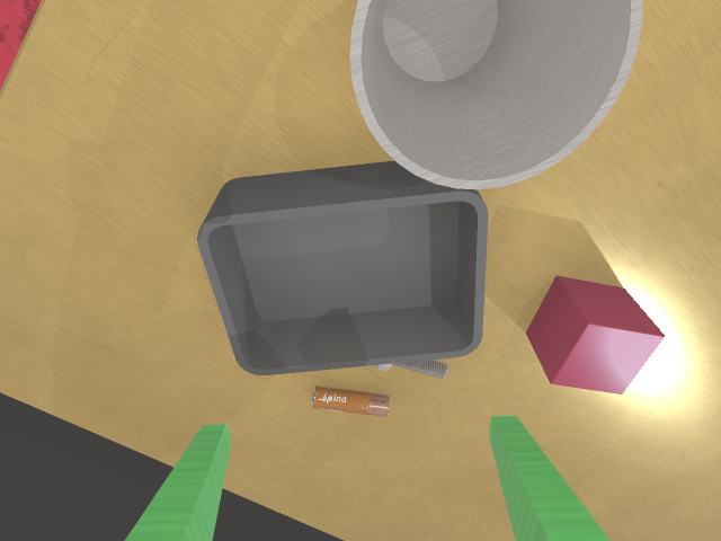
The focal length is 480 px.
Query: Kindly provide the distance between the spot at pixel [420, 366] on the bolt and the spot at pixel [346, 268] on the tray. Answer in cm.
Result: 8.1 centimetres
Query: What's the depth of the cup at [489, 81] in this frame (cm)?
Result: 19.5 centimetres
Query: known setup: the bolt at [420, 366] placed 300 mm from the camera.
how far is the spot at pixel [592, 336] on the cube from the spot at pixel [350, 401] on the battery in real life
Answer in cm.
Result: 15.4 centimetres
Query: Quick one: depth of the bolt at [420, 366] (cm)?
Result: 30 centimetres
